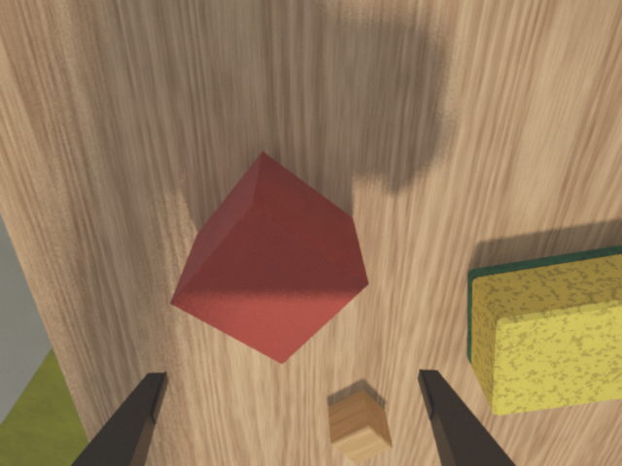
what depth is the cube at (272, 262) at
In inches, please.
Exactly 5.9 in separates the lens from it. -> 5.9 in
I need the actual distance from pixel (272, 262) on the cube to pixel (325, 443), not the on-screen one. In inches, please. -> ~7.4 in
